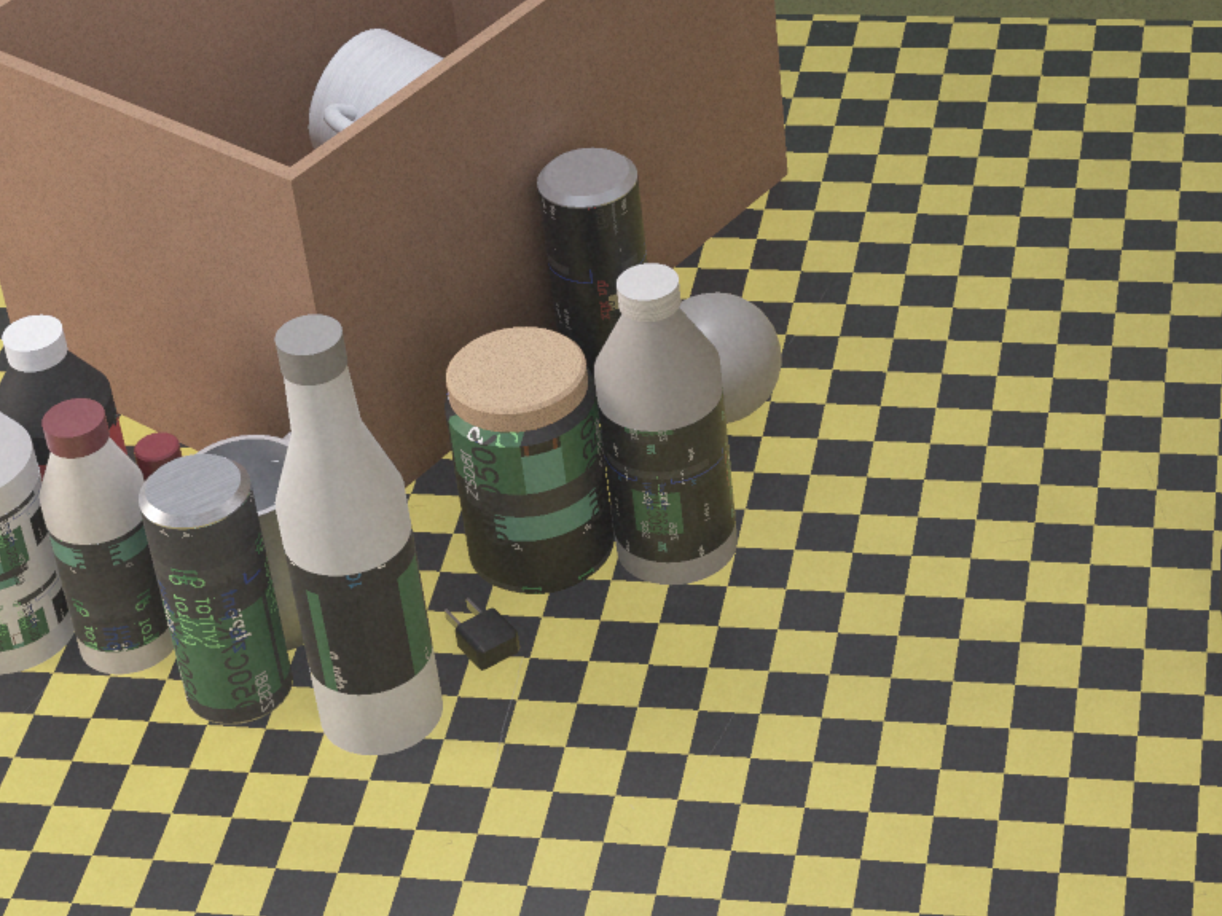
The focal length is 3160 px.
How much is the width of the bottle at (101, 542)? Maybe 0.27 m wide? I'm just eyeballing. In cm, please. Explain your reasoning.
Distance from the camera ≈ 153.5 cm
Opposite edges: (51, 545), (143, 528)
Size in pixels = √((143 − 51)² + (545 − 528)²) = 94 px
Actual size = distance from the camera × size in pixels ÷ focal length = 153.5 × 94 ÷ 3160 = 4.6 cm
